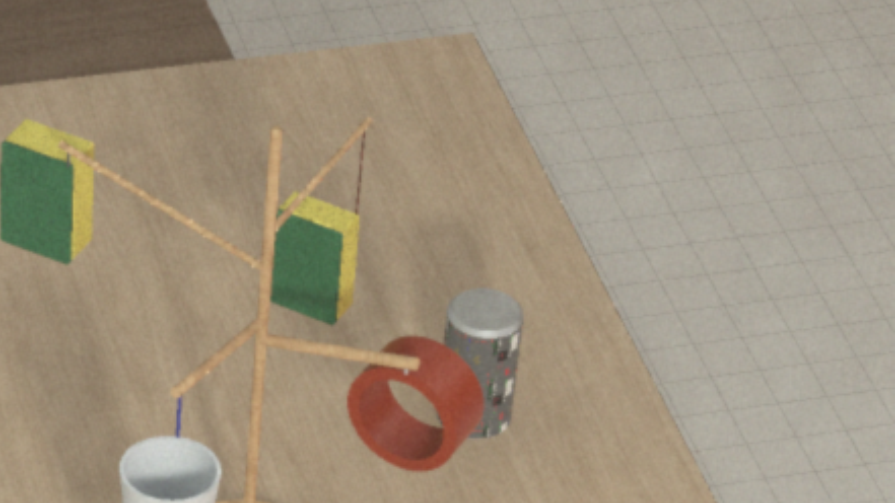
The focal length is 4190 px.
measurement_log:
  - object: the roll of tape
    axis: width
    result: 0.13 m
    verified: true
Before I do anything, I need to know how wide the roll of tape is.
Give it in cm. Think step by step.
Physical size ≈ 13.0 cm (from the question)
There's nothing to calculate: the width is 13.0 cm.
